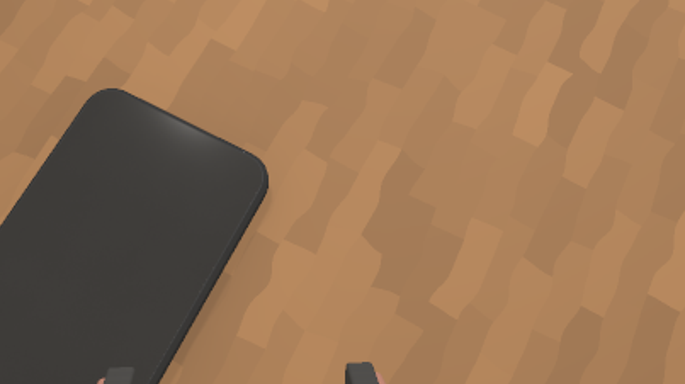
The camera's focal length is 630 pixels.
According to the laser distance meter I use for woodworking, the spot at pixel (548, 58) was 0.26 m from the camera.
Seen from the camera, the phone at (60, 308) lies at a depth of 0.2 m.
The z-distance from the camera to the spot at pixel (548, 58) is 0.26 m.
